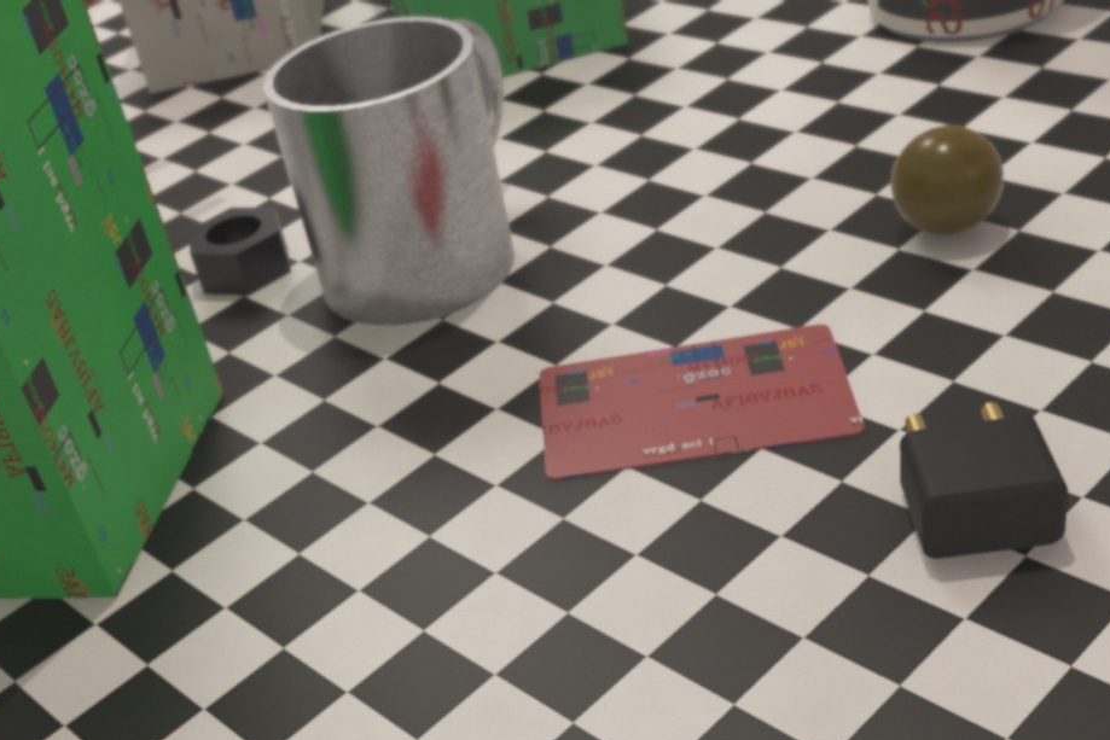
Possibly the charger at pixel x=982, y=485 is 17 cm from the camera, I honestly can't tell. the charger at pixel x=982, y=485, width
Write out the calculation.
Depth ≈ 35.0 cm
Opposite edges: (902, 488), (1058, 469)
Apparent size = √((1058 - 902)² + (488 - 469)²) = 157 px
Focal length ≈ 1500 px
Actual size = depth × apparent size / focal length = 35.0 × 157 / 1500 = 3.7 cm
